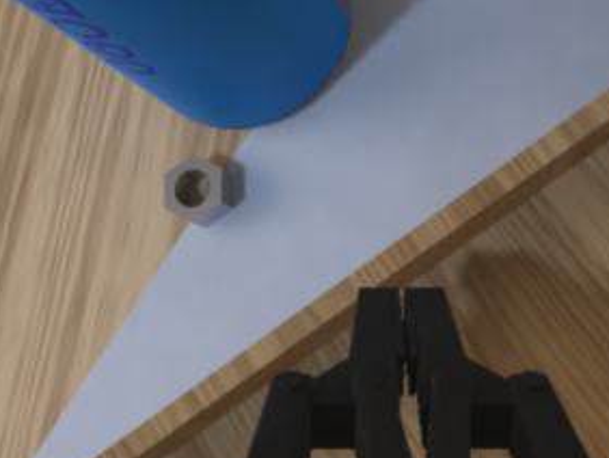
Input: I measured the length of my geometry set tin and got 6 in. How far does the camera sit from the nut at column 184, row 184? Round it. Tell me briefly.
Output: Roughly 10 in.
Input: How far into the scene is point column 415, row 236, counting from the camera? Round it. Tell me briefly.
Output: Around 8 in.
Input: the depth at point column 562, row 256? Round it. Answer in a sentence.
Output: Its depth is about 8 in.
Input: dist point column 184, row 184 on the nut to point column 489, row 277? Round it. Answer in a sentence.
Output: That's roughly 4 in.
